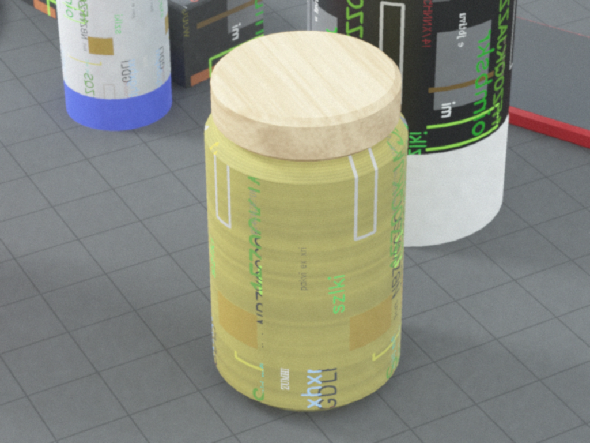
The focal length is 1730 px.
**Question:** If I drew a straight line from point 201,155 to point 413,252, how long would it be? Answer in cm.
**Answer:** 10.7cm

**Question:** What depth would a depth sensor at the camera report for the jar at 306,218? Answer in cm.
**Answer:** 51.5cm

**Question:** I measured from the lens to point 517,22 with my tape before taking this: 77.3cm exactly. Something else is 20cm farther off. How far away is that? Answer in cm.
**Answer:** 97.3cm

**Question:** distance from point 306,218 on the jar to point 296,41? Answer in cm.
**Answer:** 6cm

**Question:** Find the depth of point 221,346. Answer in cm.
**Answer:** 56.4cm

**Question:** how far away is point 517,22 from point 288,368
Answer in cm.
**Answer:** 28.2cm

